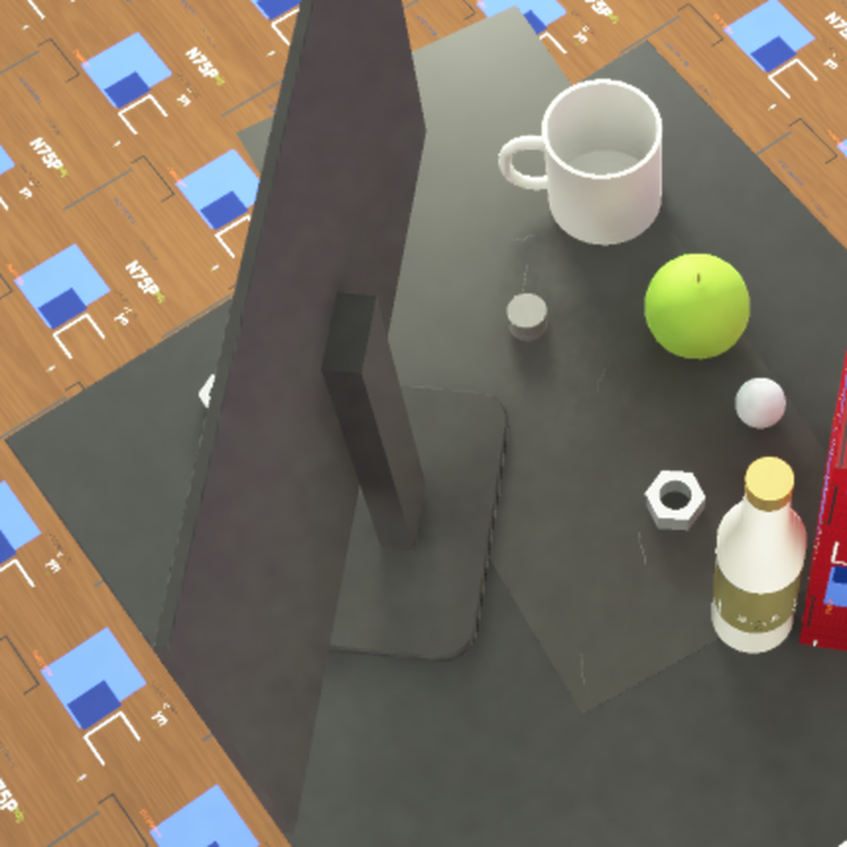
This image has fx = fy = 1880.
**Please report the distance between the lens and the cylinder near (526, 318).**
Around 1.46m

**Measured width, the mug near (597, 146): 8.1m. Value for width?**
That 8.1m doesn't fit this picture. I'd estimate 0.12m.

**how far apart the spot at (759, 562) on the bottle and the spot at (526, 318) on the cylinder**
Around 0.34m

